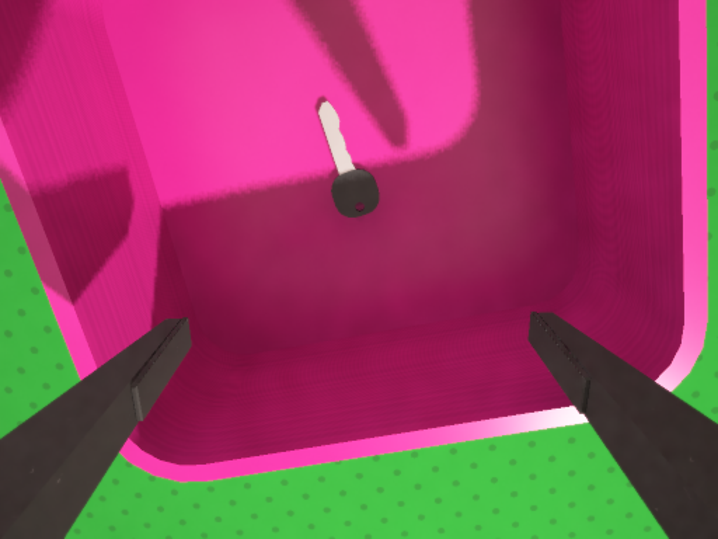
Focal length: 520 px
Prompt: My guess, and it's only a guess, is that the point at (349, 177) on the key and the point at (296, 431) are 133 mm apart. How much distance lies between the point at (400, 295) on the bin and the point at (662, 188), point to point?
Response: about 116 mm

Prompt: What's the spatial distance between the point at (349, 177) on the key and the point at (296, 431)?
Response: about 103 mm

